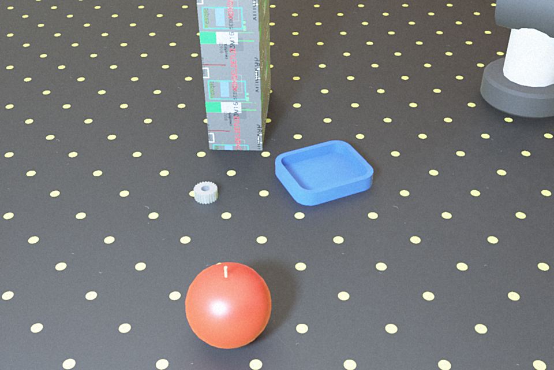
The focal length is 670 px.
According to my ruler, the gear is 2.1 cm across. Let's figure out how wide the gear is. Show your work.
Actual size = 2.1 cm (as stated)
No estimate is needed, so the answer is 2.1 cm.
